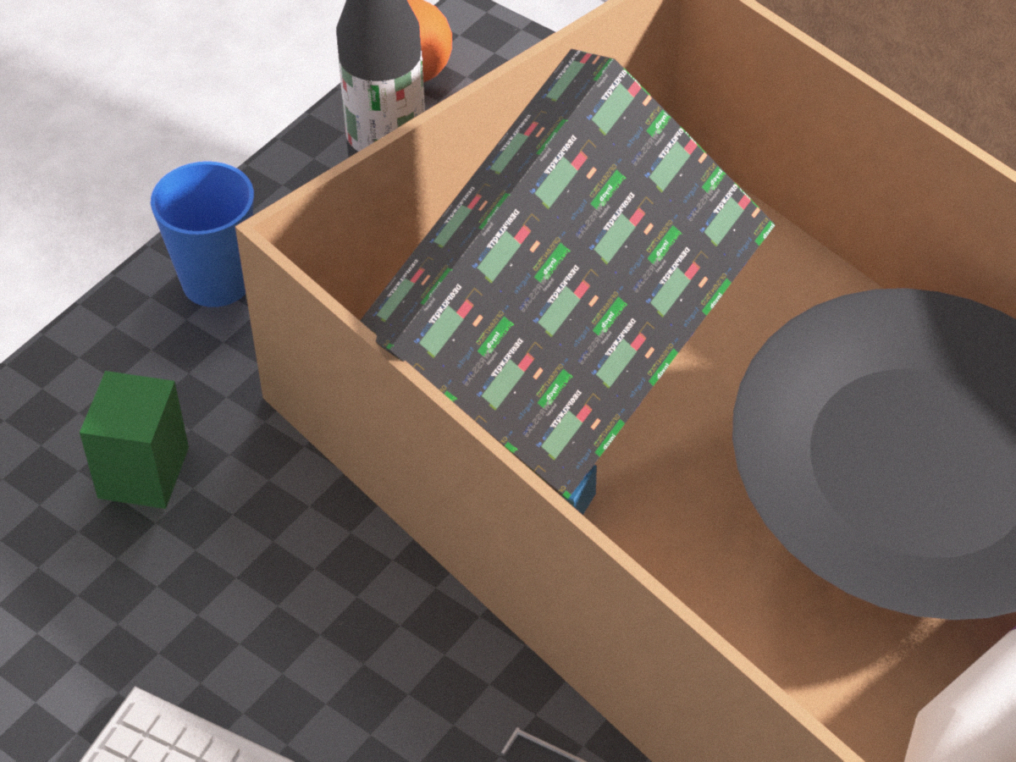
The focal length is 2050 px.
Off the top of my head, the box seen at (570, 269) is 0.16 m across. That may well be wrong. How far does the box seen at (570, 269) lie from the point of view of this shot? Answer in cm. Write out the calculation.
True size ≈ 22.2 cm
Edge pixels: (463, 410), (682, 128)
Size in pixels = √((682 − 463)² + (410 − 128)²) = 357 px
Distance = focal length × true size / size in pixels = 2050 × 22.2 / 357 = 127.5 cm
